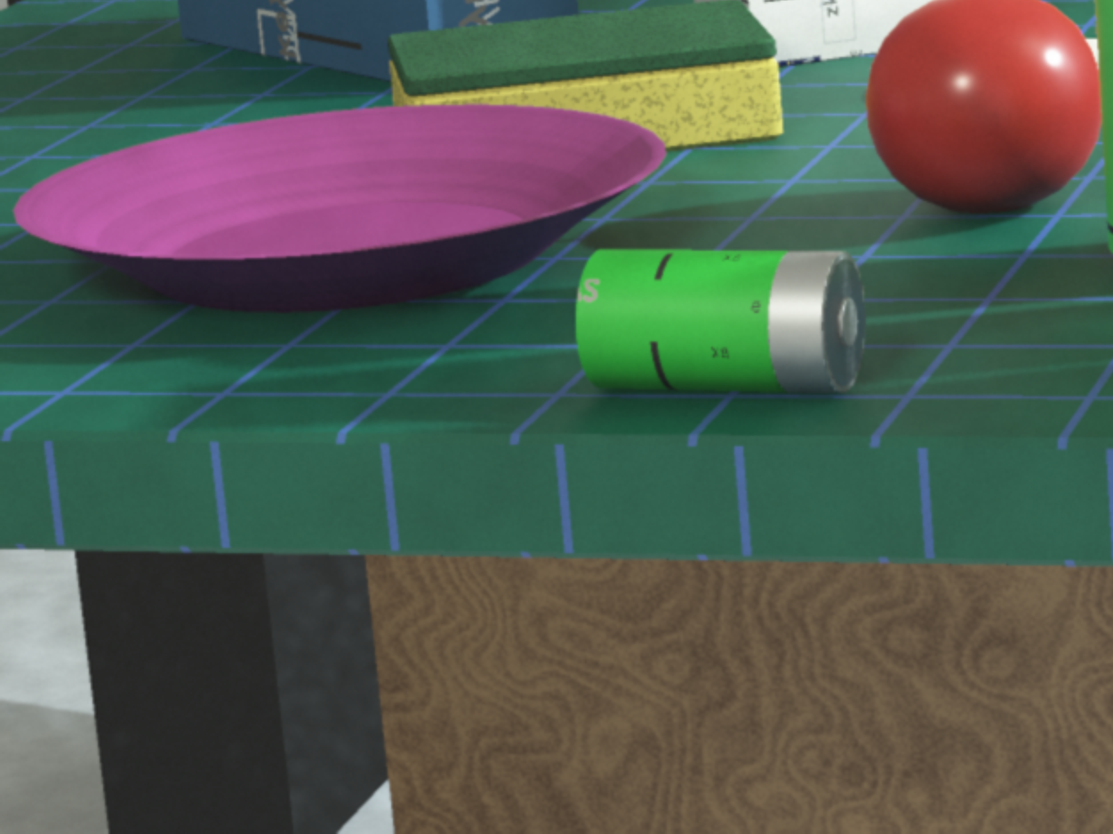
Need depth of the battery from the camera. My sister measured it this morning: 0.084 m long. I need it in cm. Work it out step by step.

Physical size = 8.4 cm (your figure)
Opposite edges: (576, 319), (864, 322)
Size in the image = √((864 - 576)² + (322 - 319)²) = 288 px
Focal length ≈ 4250 px
Distance from the camera = focal length × physical size / size in the image = 4250 × 8.4 / 288 = 124.0 cm
